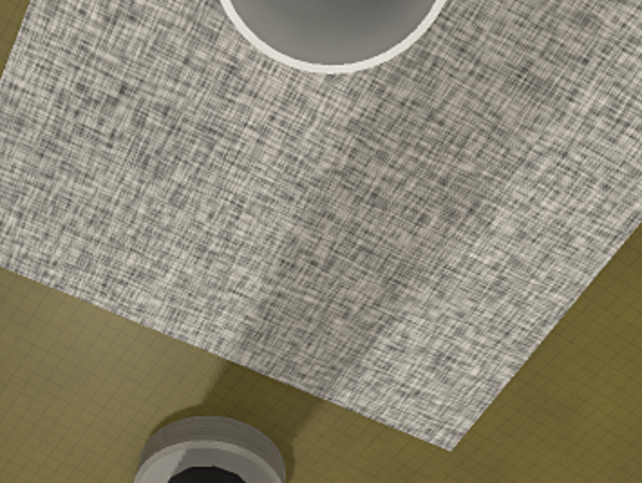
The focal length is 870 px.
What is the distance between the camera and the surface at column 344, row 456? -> 0.533 metres
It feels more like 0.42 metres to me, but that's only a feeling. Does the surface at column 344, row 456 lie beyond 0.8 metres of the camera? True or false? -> false
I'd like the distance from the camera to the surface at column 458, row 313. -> 0.474 metres
